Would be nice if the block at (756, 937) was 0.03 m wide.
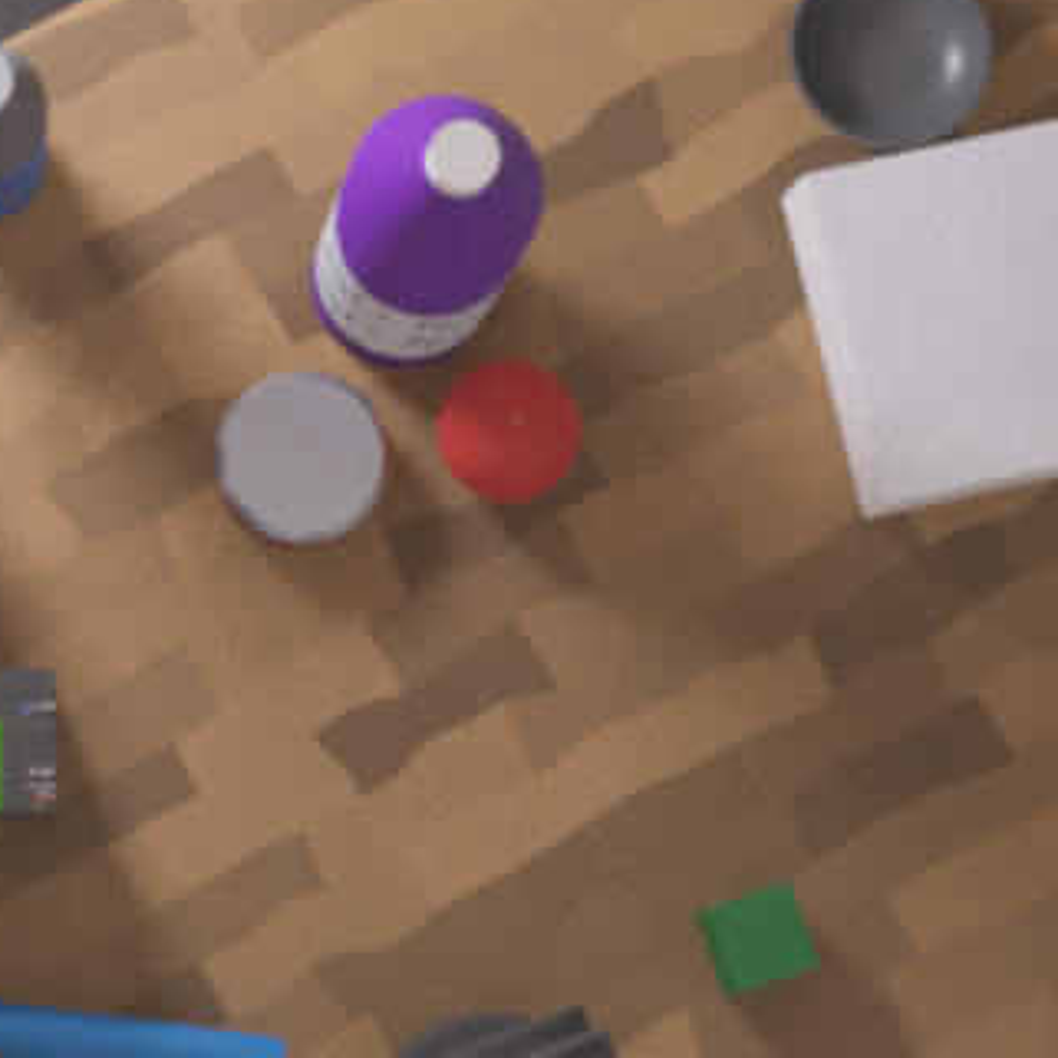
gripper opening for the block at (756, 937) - 0.05 m
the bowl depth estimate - 2.14 m
